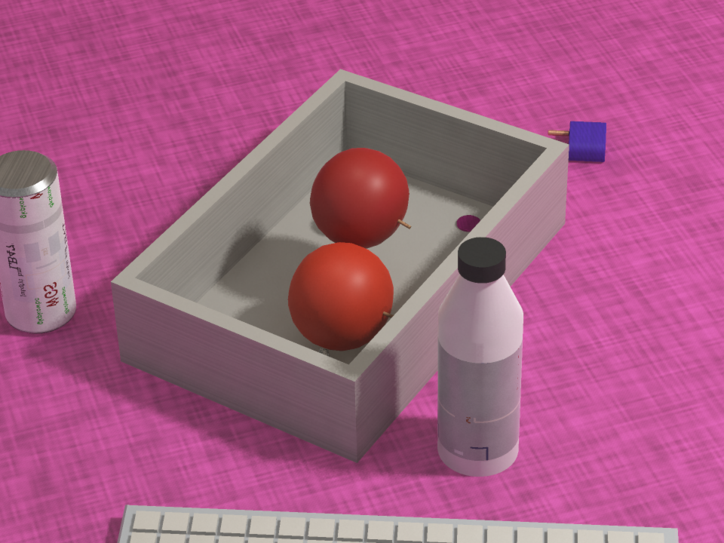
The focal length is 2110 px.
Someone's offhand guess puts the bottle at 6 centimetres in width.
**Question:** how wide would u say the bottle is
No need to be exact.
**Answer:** About 5 centimetres

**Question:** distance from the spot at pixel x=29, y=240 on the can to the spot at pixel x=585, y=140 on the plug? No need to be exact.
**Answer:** About 46 centimetres

